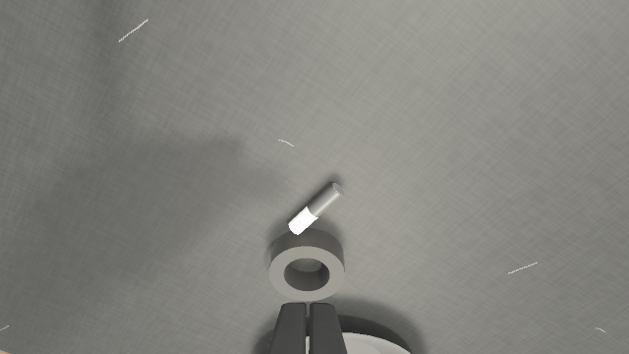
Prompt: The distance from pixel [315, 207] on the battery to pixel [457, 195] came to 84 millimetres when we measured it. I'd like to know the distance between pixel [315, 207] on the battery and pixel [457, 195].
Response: 84 millimetres

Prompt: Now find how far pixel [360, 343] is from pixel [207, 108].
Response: about 209 millimetres

